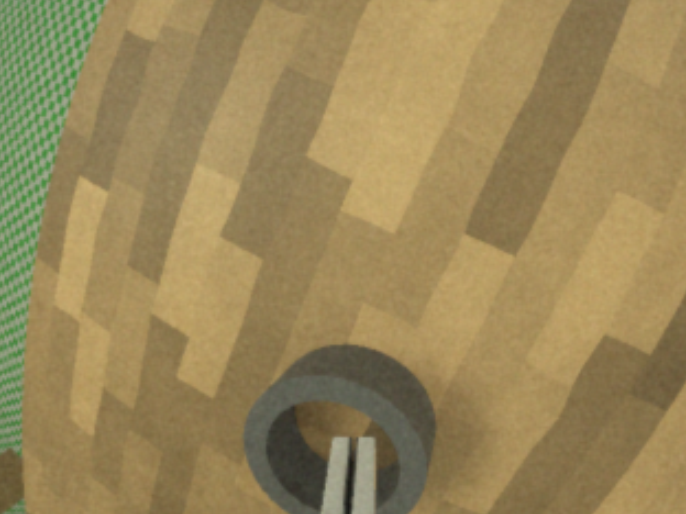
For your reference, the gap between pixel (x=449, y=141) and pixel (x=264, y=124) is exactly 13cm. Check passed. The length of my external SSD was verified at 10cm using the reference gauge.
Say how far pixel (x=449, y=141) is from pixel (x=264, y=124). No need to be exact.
13cm.
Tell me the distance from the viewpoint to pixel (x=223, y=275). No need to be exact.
37cm.
